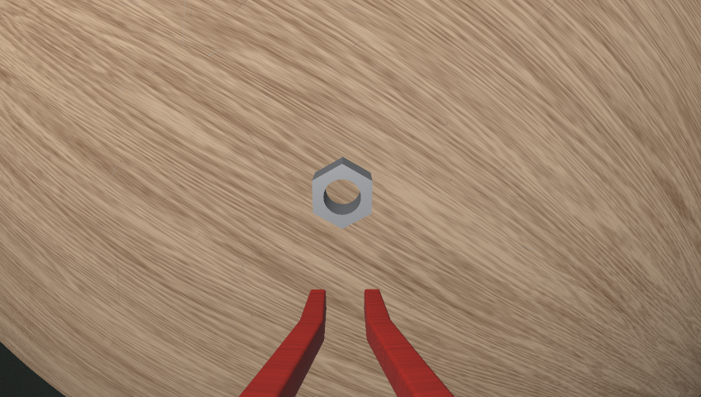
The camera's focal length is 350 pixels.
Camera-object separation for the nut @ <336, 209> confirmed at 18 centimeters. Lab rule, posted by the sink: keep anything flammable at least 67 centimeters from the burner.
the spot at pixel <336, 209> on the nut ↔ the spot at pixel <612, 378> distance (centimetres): 34
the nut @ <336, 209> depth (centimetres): 18
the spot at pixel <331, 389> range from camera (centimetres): 24
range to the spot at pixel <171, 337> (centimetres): 23
